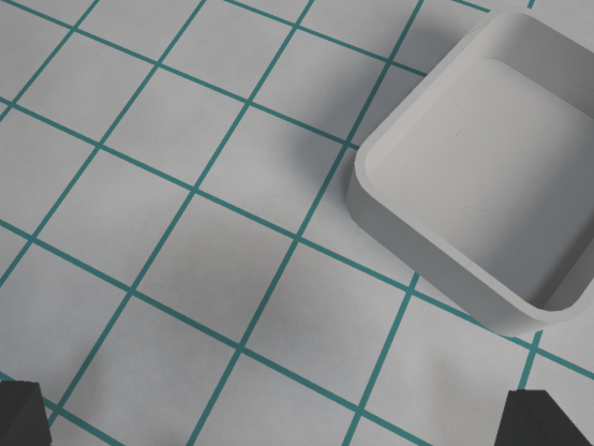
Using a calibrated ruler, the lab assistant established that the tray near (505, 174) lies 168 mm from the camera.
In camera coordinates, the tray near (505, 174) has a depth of 168 mm.
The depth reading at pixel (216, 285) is 156 mm.
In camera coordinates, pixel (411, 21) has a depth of 194 mm.
